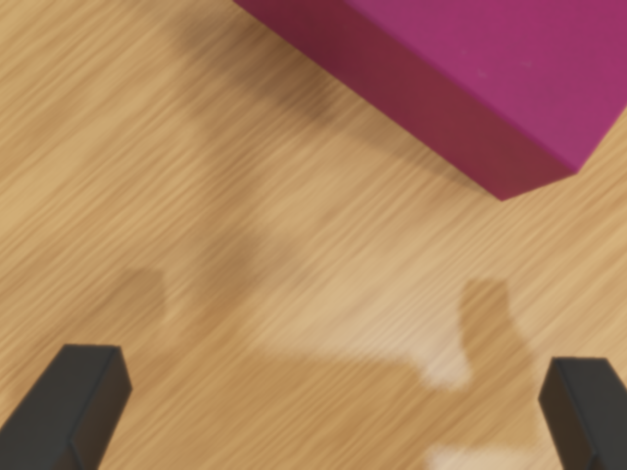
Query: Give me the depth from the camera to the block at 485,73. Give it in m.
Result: The distance between the lens and the block at 485,73 is 0.091 m.
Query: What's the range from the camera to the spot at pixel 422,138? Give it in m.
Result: Along the camera's viewing axis, the spot at pixel 422,138 is 0.132 m out.
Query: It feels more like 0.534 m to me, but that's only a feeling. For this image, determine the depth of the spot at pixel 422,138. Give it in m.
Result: The distance from the camera to the spot at pixel 422,138 is 0.132 m.
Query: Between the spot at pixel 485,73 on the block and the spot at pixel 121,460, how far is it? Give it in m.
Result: The distance from the spot at pixel 485,73 on the block to the spot at pixel 121,460 is 0.124 m.
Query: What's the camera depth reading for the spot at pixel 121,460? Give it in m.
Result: The spot at pixel 121,460 sits 0.137 m from the camera.
